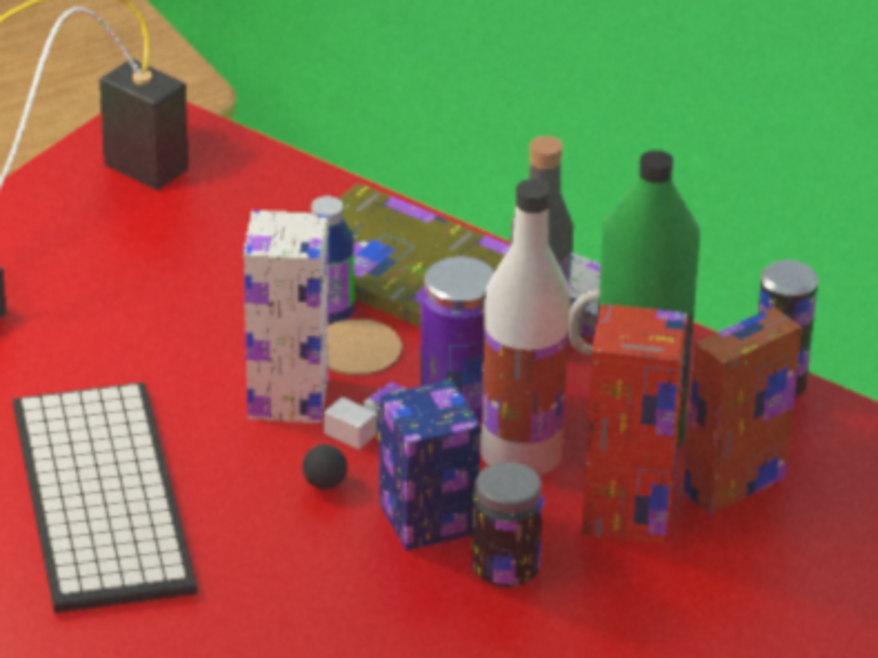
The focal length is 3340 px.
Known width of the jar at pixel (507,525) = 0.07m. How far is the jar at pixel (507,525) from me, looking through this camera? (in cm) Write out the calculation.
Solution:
True span = 7.0 cm (from the question)
Opposite edges: (474, 524), (541, 524)
Apparent span = 541 - 474 = 67 px
Distance from the camera = focal length * true span / apparent span = 3340 * 7.0 / 67 = 349.0 cm
